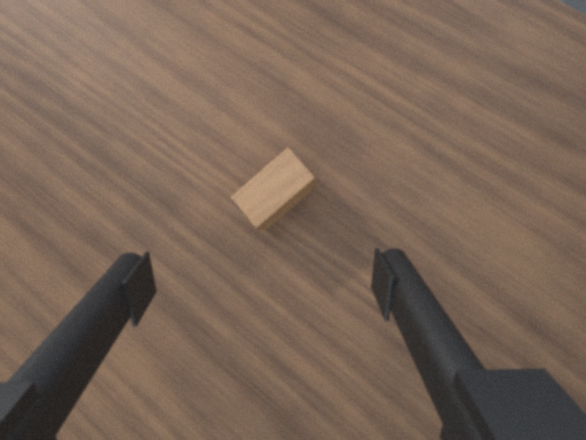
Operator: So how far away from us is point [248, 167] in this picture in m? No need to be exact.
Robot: That's 0.29m.
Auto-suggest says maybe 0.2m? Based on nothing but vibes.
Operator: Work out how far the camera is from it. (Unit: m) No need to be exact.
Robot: That's 0.29m.
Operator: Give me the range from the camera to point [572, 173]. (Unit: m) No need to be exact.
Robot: Roughly 0.26m from the viewpoint.
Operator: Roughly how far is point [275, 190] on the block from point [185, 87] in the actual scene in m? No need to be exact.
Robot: Roughly 0.14m.
